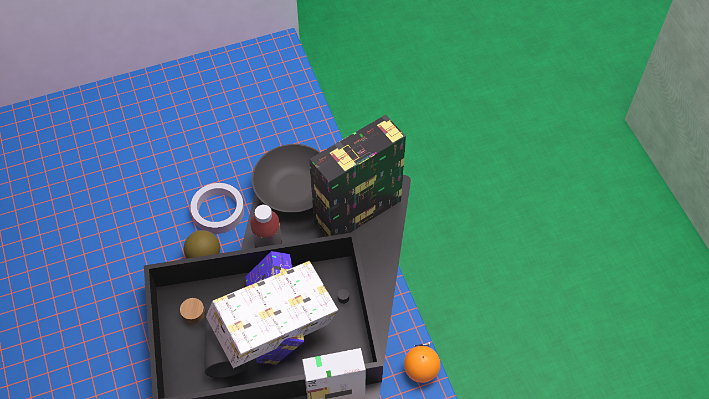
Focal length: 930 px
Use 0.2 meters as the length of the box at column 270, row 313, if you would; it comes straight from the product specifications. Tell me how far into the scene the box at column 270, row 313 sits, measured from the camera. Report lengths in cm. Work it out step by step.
True size ≈ 20.0 cm (given)
Edges: (216, 337), (325, 287)
Apparent size = √((325 − 216)² + (337 − 287)²) = 120 px
Depth = focal length × true size ÷ apparent size = 930 × 20.0 ÷ 120 = 155.0 cm
